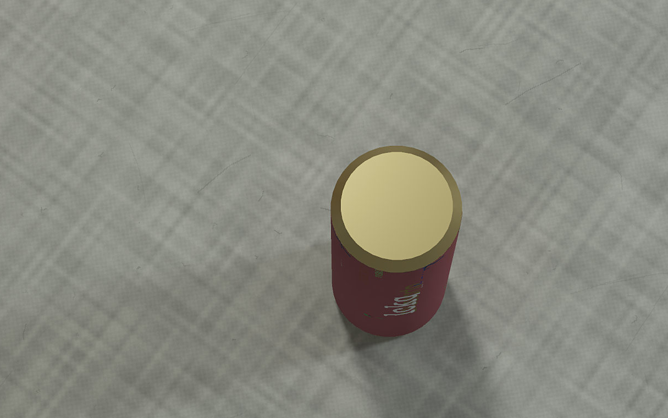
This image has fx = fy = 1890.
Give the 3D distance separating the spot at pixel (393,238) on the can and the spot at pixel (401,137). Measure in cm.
Roughly 15.9 centimetres

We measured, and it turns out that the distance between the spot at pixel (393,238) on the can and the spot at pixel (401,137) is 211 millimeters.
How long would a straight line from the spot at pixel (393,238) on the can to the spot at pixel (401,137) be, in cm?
21.1 centimetres

